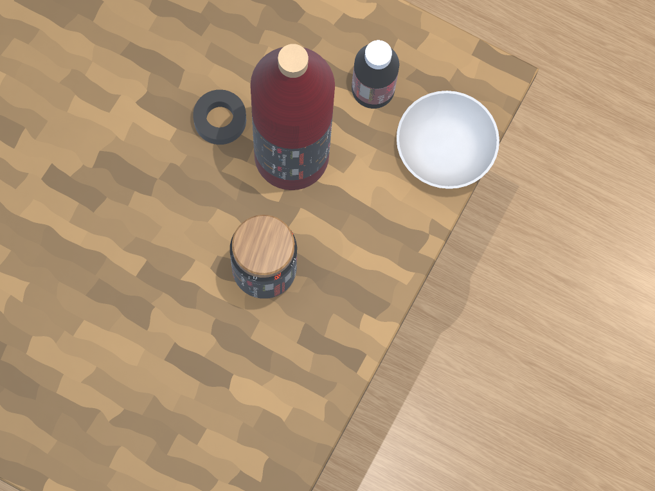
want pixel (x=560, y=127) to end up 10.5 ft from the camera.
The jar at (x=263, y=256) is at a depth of 6 ft.
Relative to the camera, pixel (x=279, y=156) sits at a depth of 6 ft.
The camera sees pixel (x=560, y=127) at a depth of 9.1 ft.
